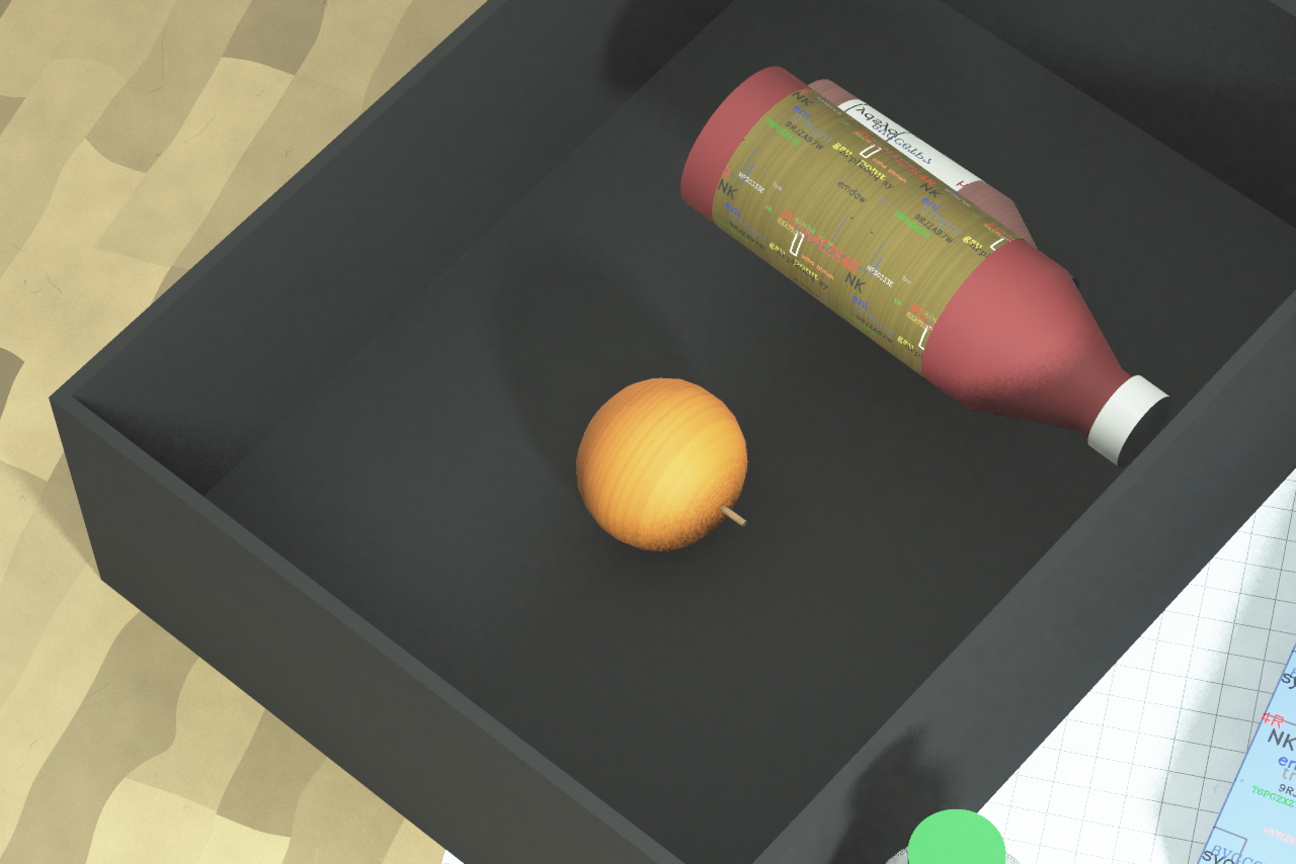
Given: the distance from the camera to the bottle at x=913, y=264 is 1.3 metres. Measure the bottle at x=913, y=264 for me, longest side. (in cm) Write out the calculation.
Distance = 130.0 cm, as given
Opposite edges: (711, 118), (1152, 437)
Apparent size = √((1152 - 711)² + (437 - 118)²) = 544 px
Focal length ≈ 4290 px
Actual size = distance · apparent size / focal length = 130.0 · 544 / 4290 = 16.5 cm
